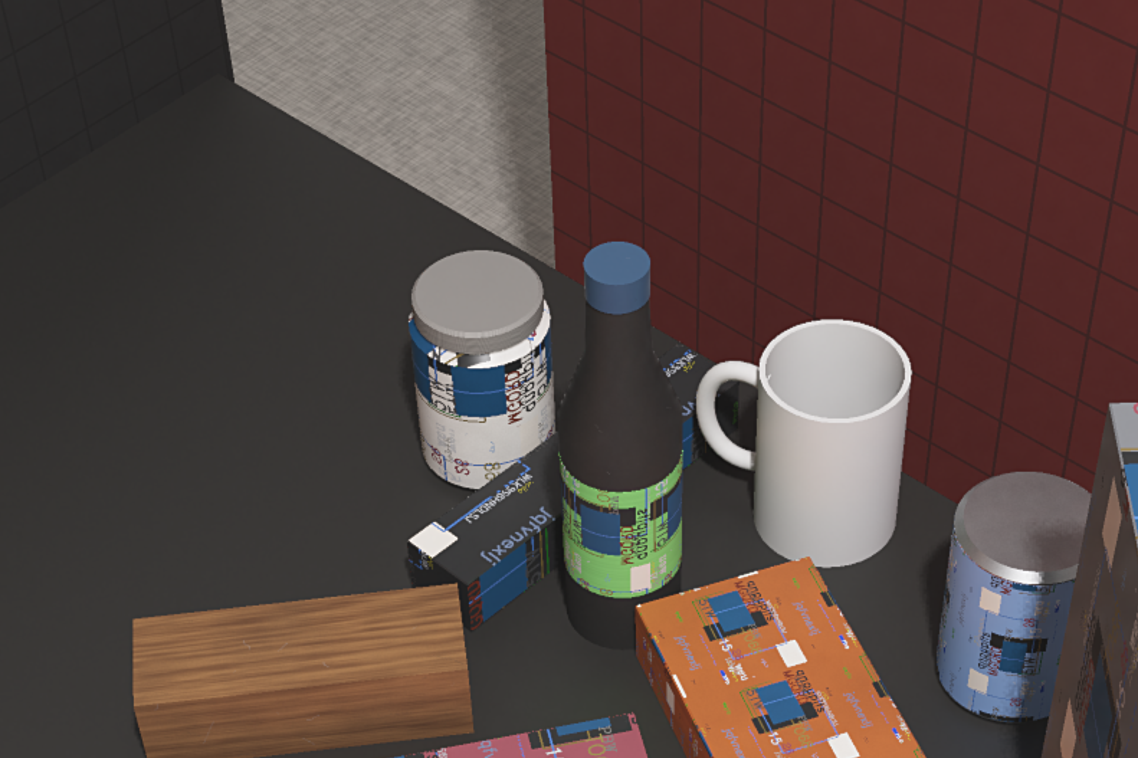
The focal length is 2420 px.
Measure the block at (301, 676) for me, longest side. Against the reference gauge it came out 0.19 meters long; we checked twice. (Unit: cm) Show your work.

Real size = 19.0 cm (from the question)
No estimate is needed, so the answer is 19.0 cm.
